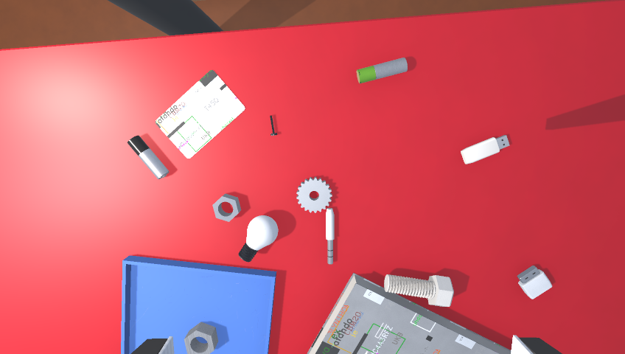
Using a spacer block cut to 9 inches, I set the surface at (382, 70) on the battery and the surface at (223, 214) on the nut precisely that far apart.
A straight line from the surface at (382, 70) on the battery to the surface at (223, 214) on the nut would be 9 inches long.
